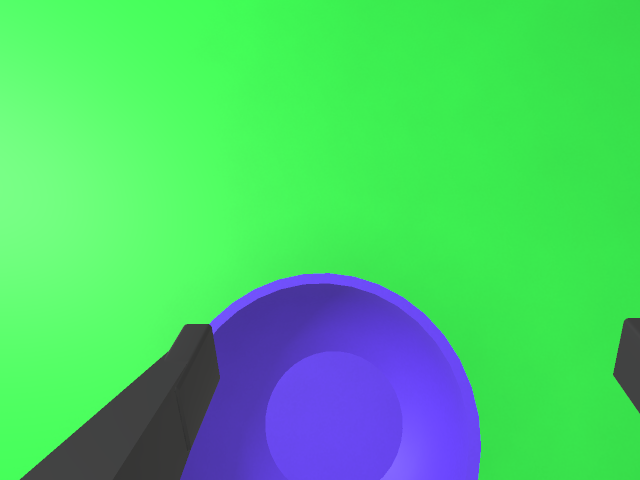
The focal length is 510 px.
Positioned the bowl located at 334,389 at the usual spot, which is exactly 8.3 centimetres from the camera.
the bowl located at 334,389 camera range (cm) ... 8.3
